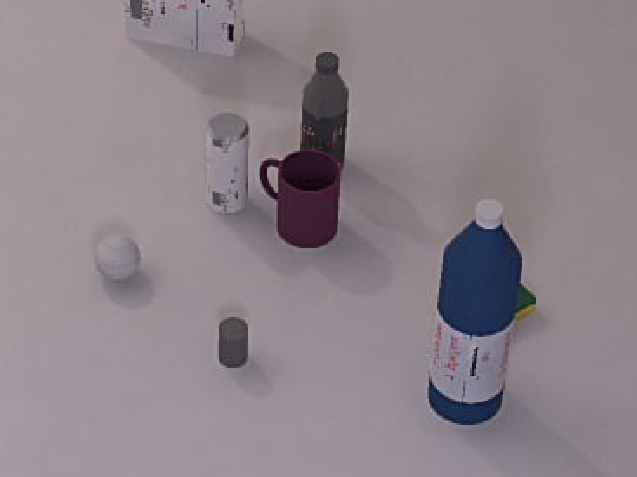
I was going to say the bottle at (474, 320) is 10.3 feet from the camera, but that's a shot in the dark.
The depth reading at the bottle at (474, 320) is 7.5 feet.
